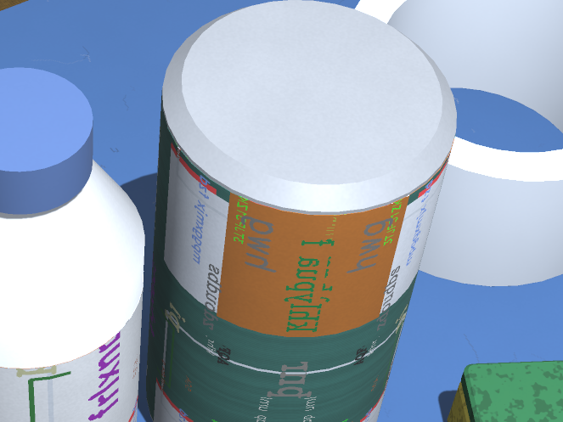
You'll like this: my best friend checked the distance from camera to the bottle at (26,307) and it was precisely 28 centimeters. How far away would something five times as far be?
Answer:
140 centimeters
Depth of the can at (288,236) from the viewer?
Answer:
28 centimeters
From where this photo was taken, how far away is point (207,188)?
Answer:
28 centimeters
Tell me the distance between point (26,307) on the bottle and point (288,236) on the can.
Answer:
5.1 centimeters
